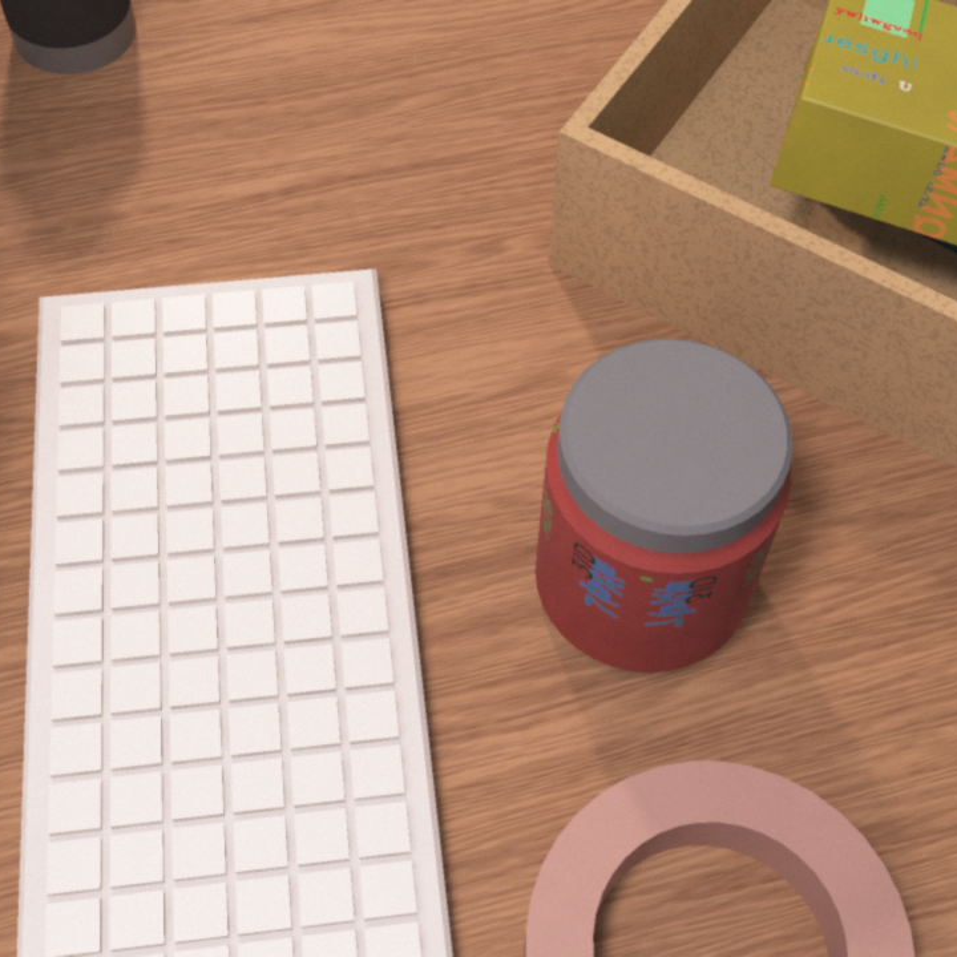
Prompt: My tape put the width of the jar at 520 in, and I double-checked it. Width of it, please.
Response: I think there's been a mix-up: it looks like 2.9 in, not 520 in.

